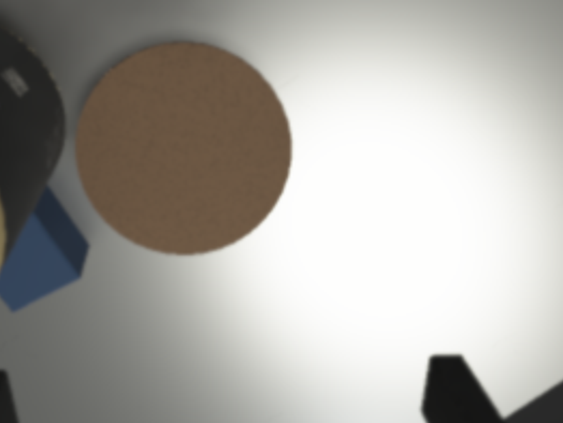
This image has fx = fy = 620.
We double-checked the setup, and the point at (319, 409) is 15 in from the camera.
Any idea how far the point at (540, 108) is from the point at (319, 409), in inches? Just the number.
8.2
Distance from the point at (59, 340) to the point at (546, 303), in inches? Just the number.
11.1
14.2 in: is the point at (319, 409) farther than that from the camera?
yes
